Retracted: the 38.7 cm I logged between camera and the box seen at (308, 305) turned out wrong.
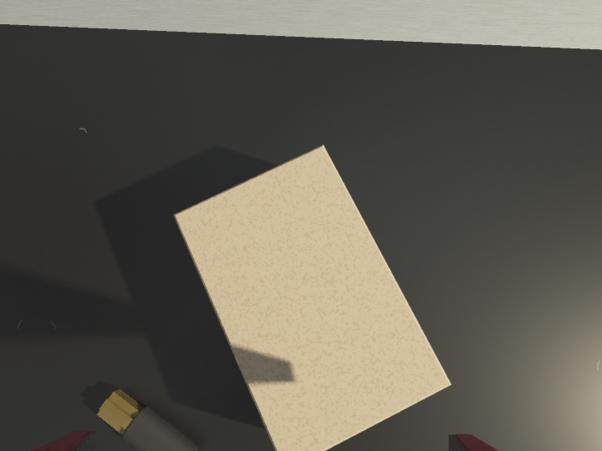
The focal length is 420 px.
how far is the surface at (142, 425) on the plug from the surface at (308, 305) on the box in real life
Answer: The surface at (308, 305) on the box and the surface at (142, 425) on the plug are 9.3 cm apart.
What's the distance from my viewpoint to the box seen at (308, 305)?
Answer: Measured from the camera, the box seen at (308, 305) is 15.7 cm away.
